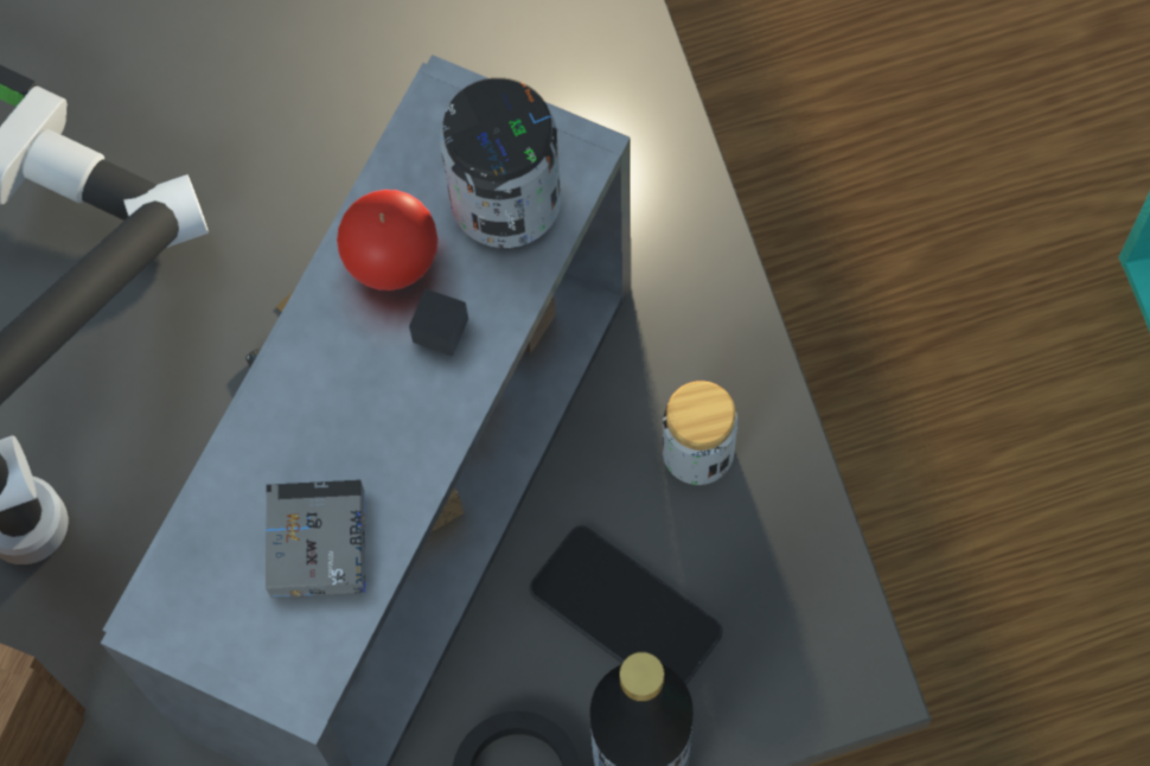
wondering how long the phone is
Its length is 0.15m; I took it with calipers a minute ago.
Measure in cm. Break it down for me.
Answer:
Real size = 15.0 cm (from the question)
Answer: 15.0 cm
